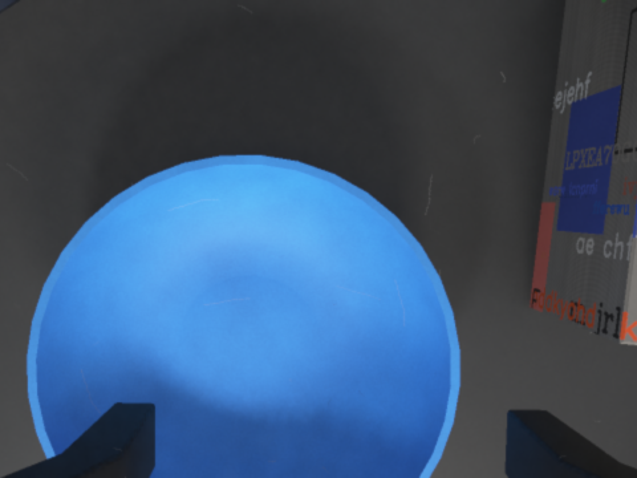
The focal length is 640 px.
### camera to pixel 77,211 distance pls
25 cm.

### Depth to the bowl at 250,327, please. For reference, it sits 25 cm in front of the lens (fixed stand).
25 cm.

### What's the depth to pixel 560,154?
25 cm.

